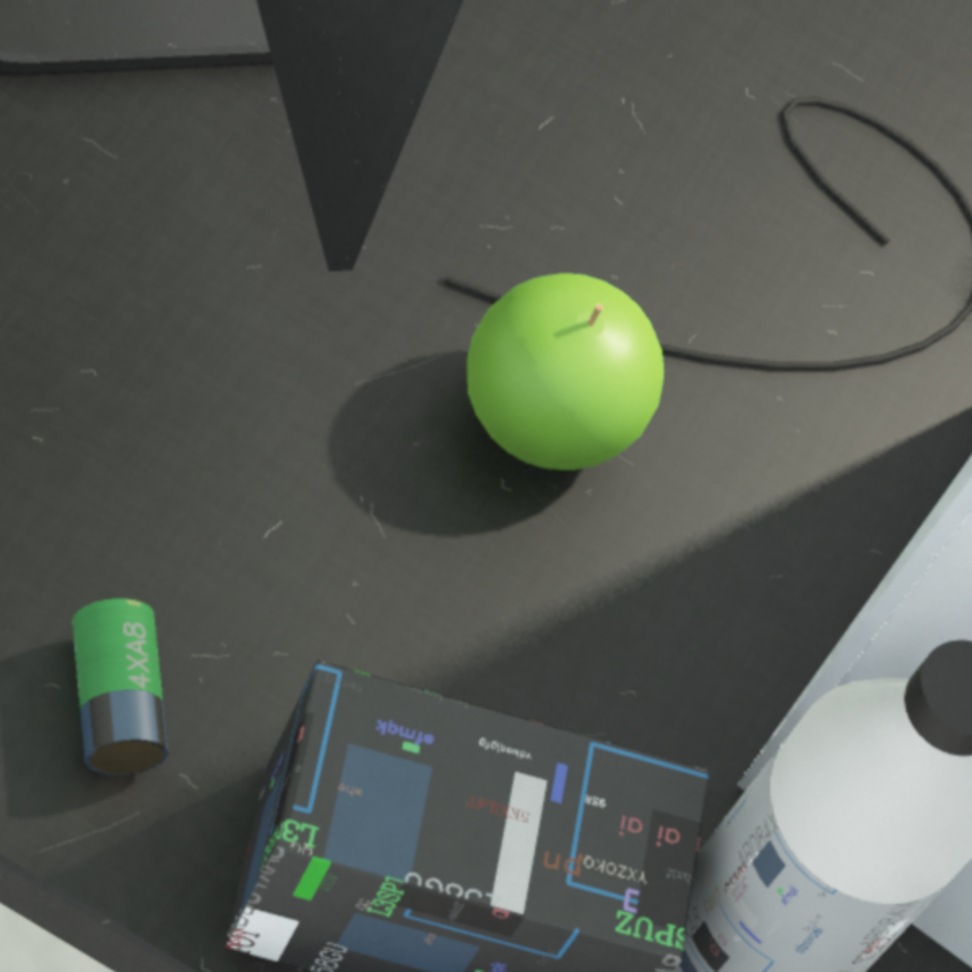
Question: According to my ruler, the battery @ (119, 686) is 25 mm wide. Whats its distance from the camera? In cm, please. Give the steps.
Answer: Real size ≈ 2.5 cm (given)
Endpoints: (78, 690), (159, 683)
Apparent size = √((159 - 78)² + (690 - 683)²) = 81 px
Focal length ≈ 3340 px
Depth = focal length × real size / apparent size = 3340 × 2.5 / 81 = 103.1 cm
